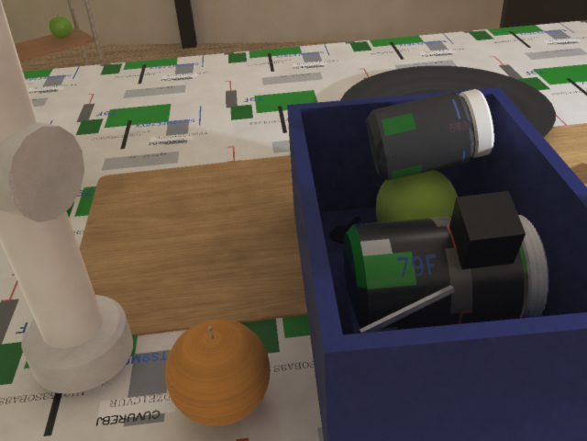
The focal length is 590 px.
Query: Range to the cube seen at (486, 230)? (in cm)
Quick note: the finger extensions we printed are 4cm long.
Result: 38.6 centimetres
